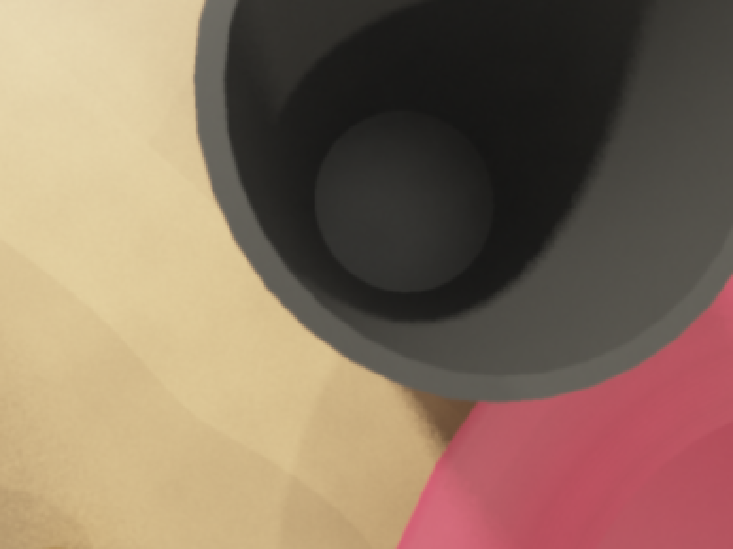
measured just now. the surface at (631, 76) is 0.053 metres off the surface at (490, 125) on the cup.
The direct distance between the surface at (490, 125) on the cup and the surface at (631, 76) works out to 0.053 metres.
